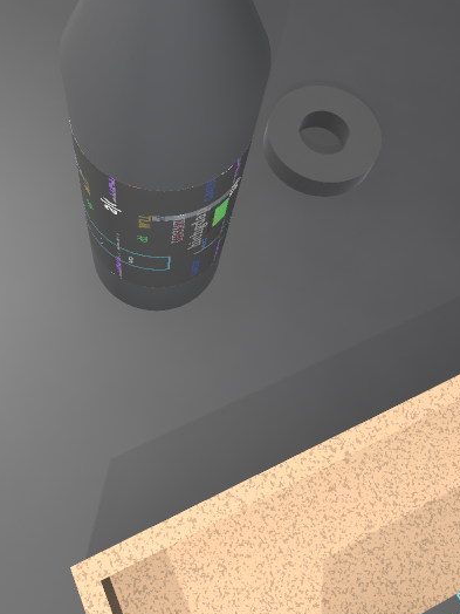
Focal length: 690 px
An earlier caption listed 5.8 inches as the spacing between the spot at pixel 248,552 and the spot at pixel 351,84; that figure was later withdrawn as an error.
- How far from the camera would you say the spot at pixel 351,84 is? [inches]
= 18.3
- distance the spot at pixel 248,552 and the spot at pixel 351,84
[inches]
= 11.7
